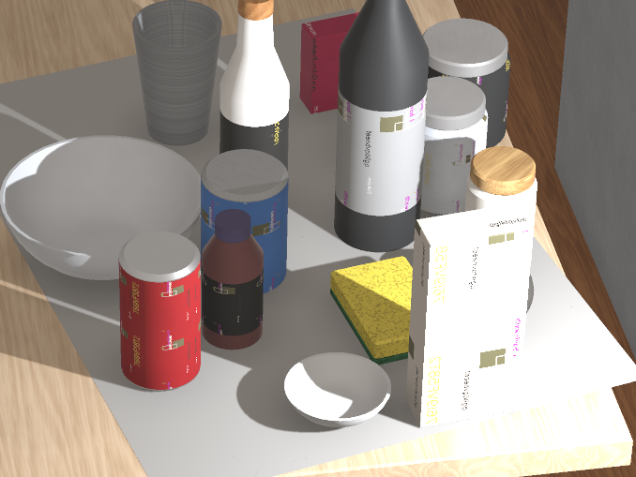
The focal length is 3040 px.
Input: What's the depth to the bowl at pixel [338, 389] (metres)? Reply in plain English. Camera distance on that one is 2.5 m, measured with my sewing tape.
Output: Depth: 2.5 m.
